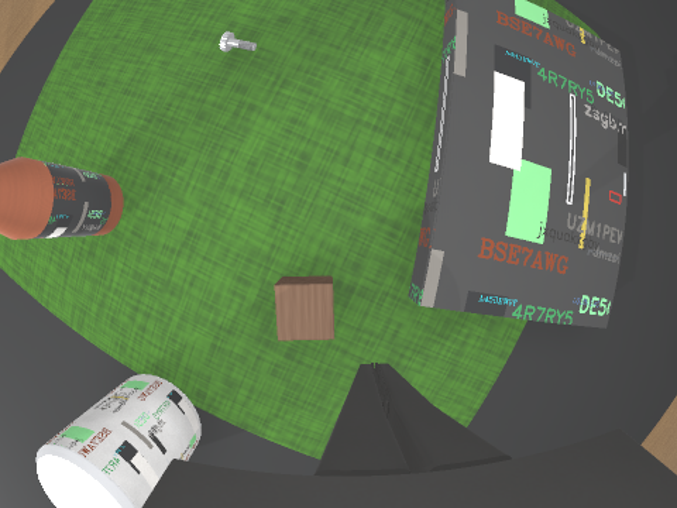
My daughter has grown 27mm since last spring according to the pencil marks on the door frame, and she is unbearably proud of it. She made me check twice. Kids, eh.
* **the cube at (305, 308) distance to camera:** 179mm
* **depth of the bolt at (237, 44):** 188mm
